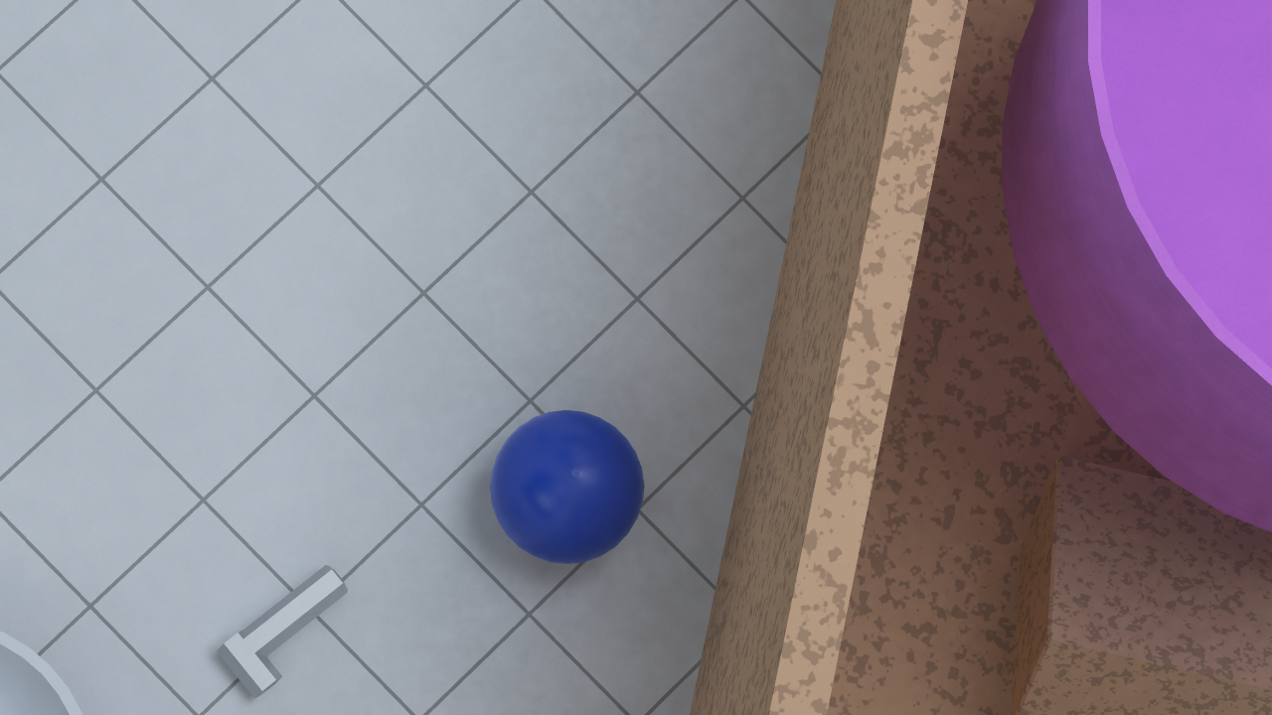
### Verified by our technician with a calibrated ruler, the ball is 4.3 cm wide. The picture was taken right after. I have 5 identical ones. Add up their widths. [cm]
21.5

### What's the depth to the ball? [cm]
125.1

